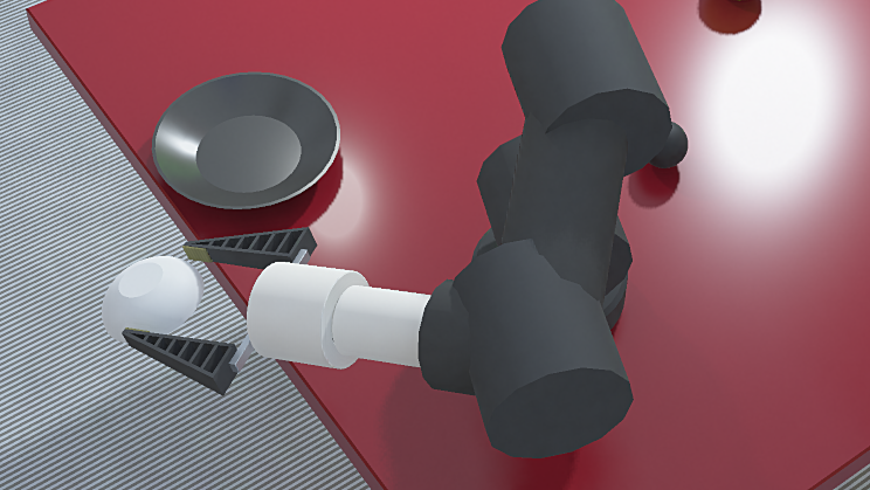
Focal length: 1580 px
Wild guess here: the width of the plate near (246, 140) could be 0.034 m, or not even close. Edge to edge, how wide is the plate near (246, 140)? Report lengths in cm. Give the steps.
Distance: about 139.5 cm
Edge pixels: (152, 140), (339, 140)
Apparent span = 339 - 152 = 187 px
Actual span = distance * apparent span / focal length = 139.5 * 187 / 1580 = 16.5 cm
